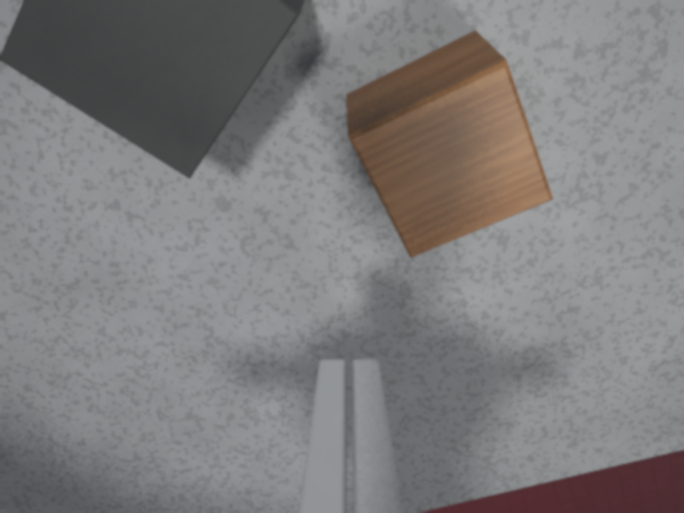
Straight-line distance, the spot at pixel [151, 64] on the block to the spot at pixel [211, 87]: 1.7 cm.
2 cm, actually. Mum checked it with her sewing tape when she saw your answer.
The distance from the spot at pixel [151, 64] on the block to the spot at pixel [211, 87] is 2 cm.
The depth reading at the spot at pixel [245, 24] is 18 cm.
